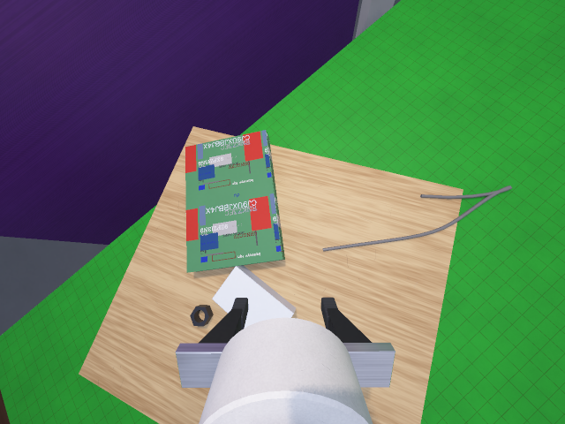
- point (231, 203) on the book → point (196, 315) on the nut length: 17.3 centimeters
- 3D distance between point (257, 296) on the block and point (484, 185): 35.5 centimeters
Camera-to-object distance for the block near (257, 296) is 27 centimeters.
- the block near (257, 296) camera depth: 27 centimeters
